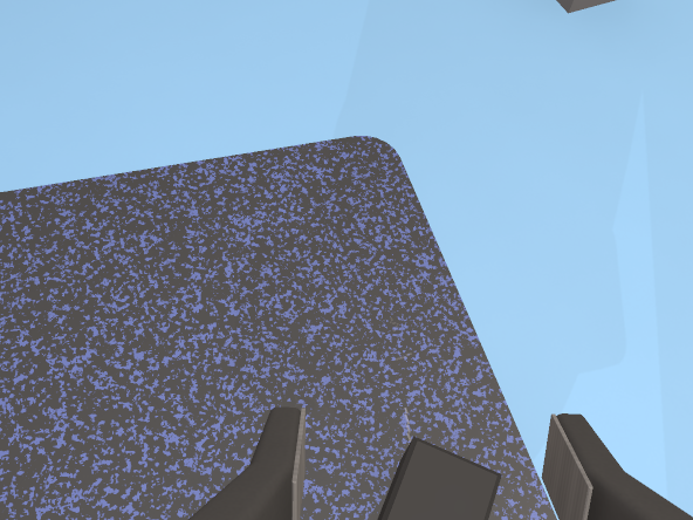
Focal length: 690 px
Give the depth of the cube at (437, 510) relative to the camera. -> Around 14.6 centimeters.
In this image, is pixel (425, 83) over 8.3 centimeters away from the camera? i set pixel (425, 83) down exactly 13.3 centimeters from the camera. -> Yep.
